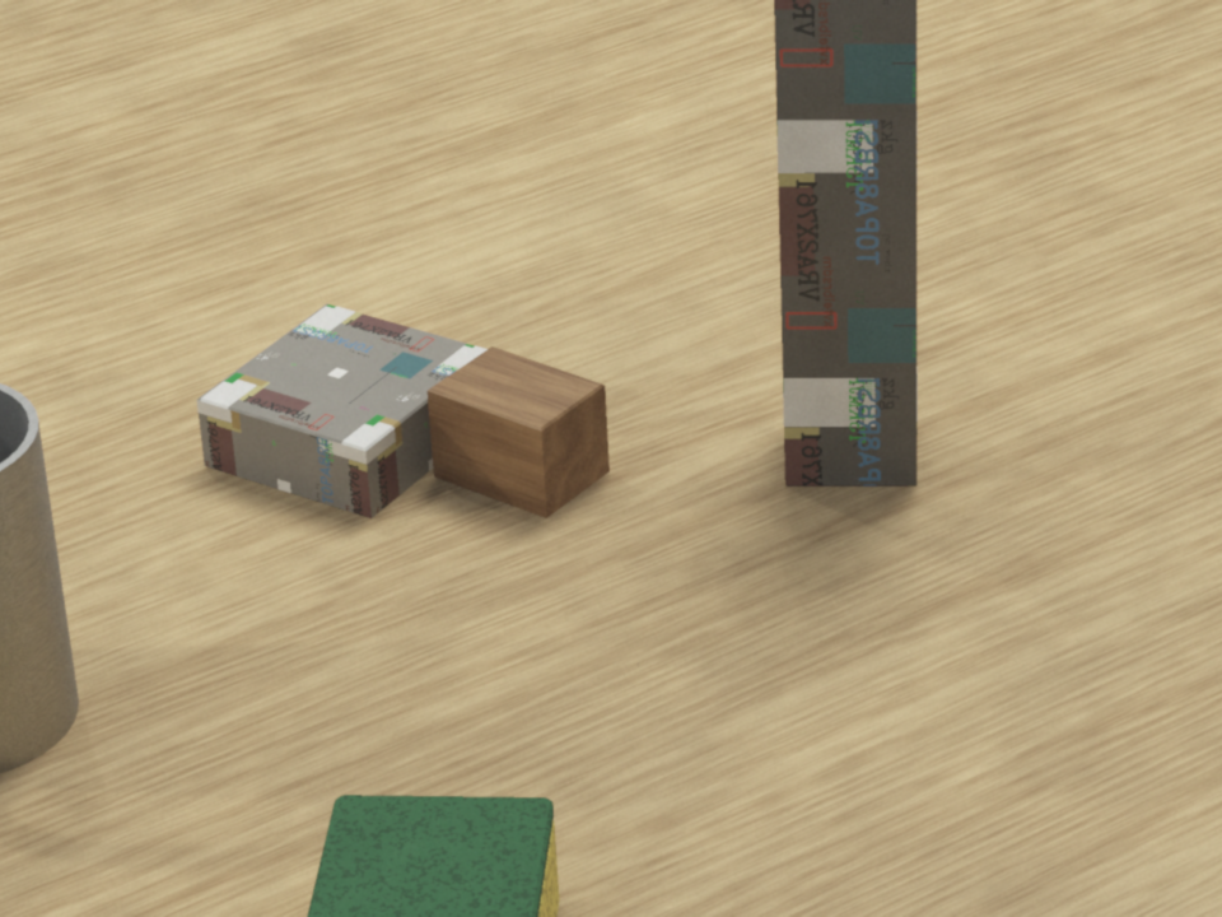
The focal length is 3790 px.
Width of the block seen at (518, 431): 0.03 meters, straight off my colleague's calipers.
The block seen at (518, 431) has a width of 0.03 meters.
